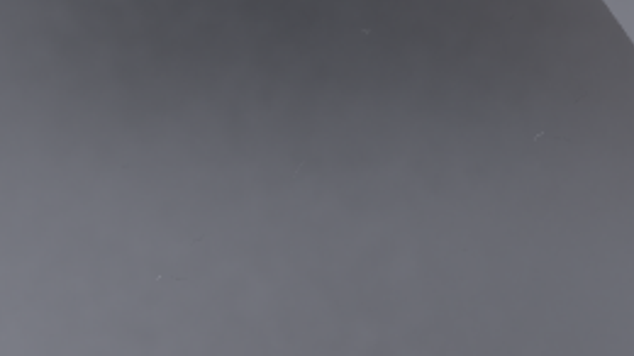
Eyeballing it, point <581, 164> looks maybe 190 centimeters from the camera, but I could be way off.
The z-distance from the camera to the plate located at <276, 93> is 18.7 centimeters.
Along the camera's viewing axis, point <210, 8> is 18.2 centimeters out.
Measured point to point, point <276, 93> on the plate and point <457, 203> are 3.2 centimeters apart.
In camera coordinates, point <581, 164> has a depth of 19 centimeters.
